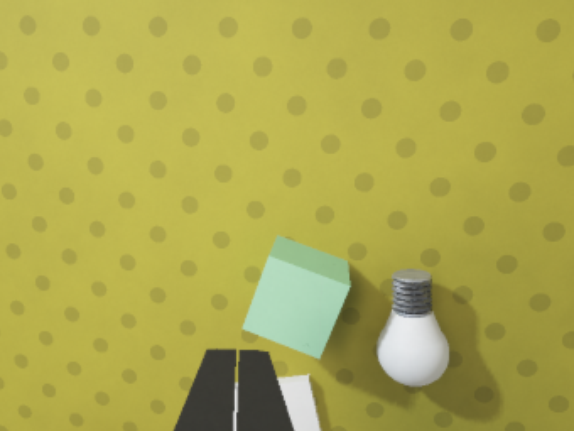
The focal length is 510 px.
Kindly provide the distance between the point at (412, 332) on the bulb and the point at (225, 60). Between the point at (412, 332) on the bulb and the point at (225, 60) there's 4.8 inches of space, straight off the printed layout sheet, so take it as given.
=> 4.8 inches
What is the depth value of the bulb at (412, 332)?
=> 7.3 inches
